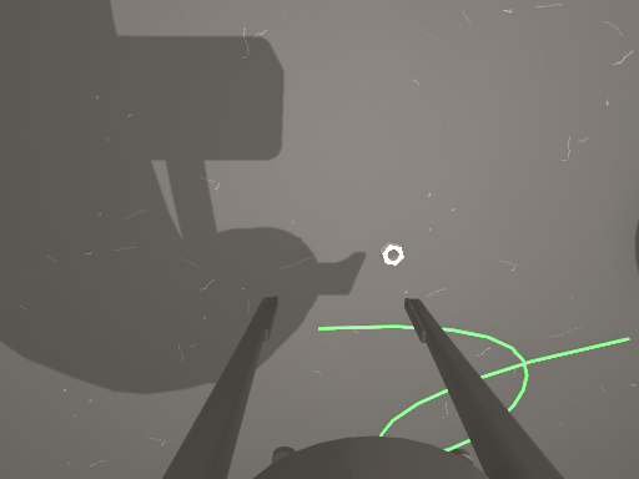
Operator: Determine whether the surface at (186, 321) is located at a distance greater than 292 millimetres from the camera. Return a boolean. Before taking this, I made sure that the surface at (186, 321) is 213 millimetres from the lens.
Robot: False
